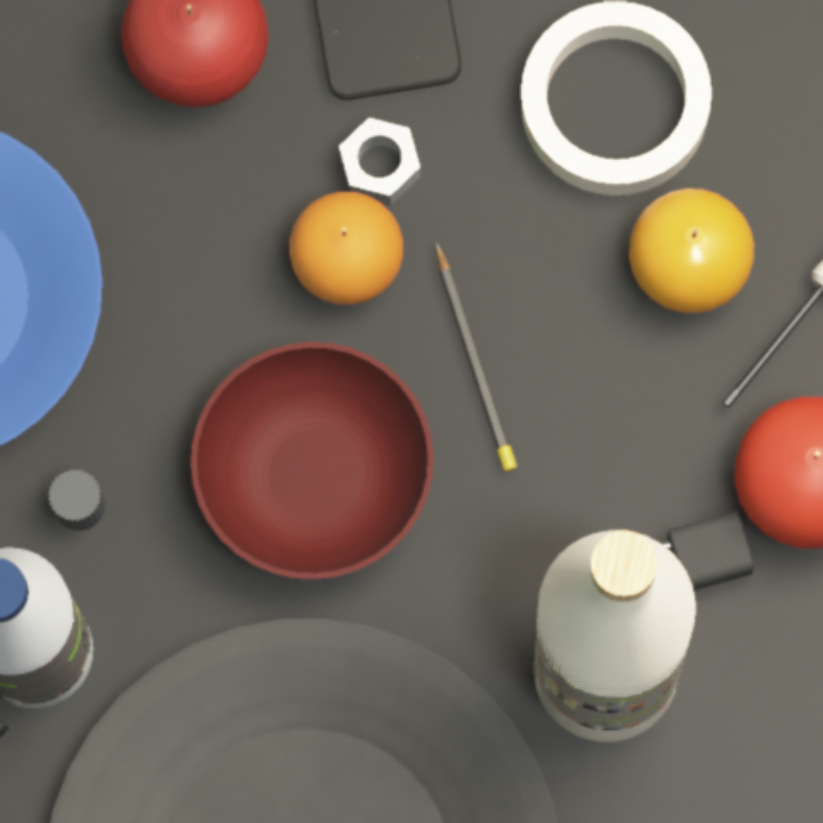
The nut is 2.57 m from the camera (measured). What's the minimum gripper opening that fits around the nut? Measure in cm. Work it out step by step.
Depth = 257.0 cm (as stated)
Opposite edges: (344, 171), (414, 152)
Apparent size = sqrt((414 - 344)^2 + (171 - 152)^2) = 73 px
Focal length ≈ 4180 px
Real size = depth * apparent size / focal length = 257.0 * 73 / 4180 = 4.5 cm
